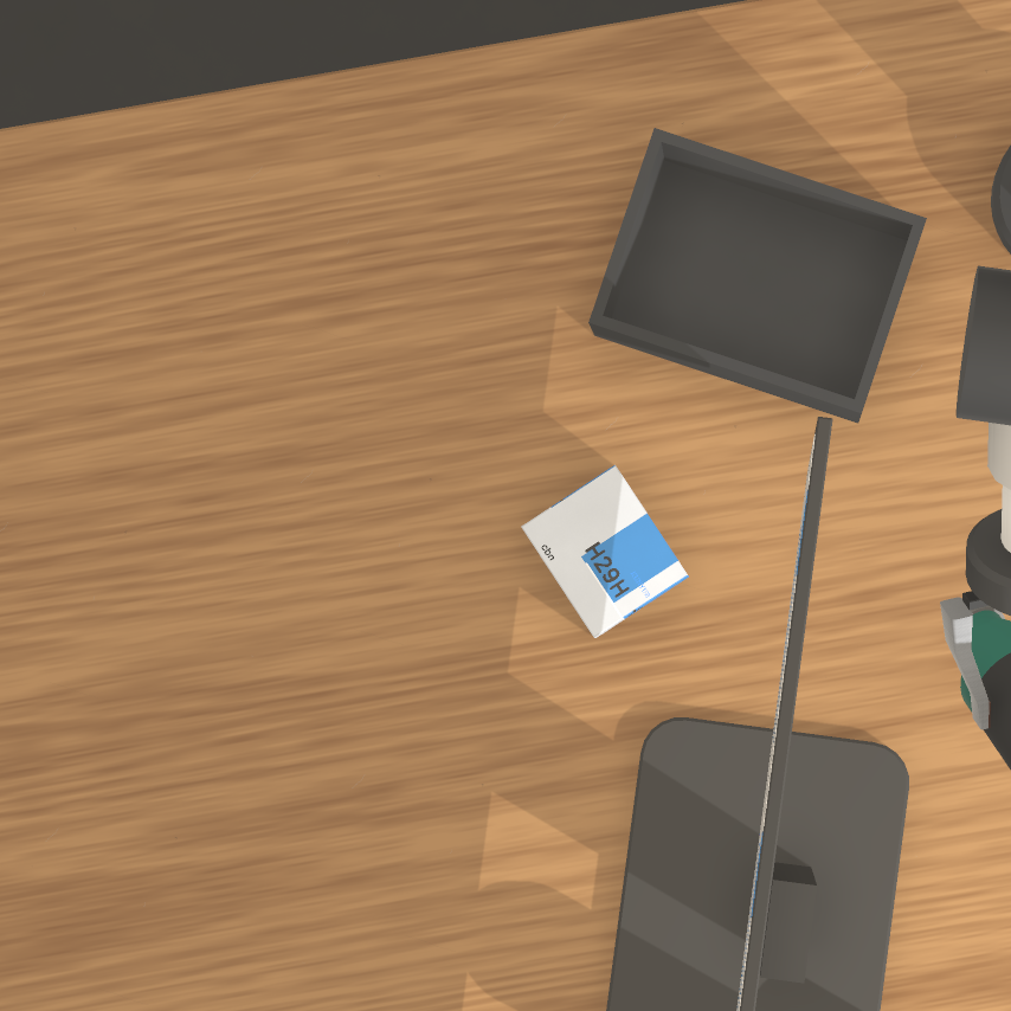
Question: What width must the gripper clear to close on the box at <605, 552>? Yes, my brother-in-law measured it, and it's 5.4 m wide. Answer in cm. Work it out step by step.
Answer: 5.4 m can't be right, so I'll go by the picture.
Distance from the camera ≈ 255.7 cm
Opposite edges: (557, 582), (651, 520)
Size in pixels = √((651 - 557)² + (582 - 520)²) = 113 px
Focal length ≈ 4090 px
Actual size = distance from the camera × size in pixels / focal length = 255.7 × 113 / 4090 = 7.1 cm
